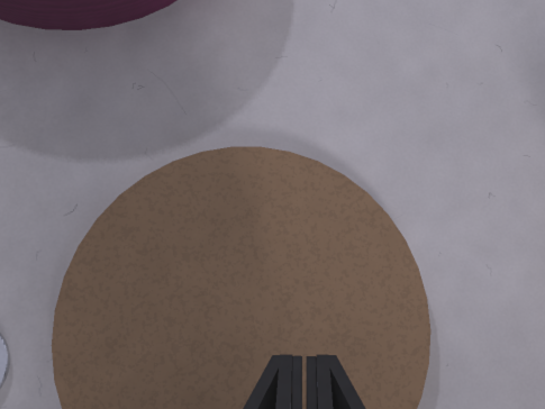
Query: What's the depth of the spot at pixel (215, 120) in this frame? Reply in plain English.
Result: Relative to the camera, the spot at pixel (215, 120) sits at a depth of 0.169 m.
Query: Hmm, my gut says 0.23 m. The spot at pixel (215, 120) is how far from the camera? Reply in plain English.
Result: The distance from the camera to the spot at pixel (215, 120) is 0.169 m.
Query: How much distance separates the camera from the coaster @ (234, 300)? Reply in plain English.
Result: Seen from the camera, the coaster @ (234, 300) lies at a depth of 0.151 m.
